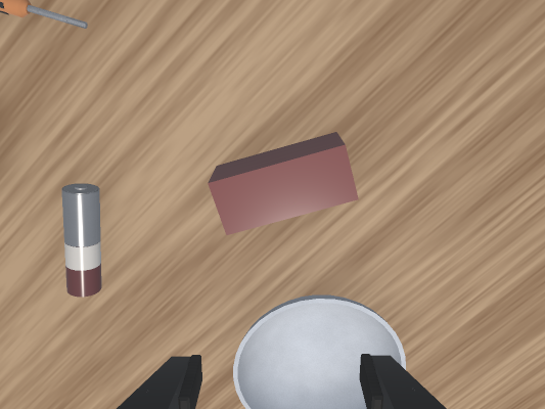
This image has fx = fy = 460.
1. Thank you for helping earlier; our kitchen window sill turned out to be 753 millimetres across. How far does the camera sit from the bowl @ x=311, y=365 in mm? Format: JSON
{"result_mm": 333}
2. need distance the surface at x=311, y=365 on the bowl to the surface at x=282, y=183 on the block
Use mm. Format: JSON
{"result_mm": 155}
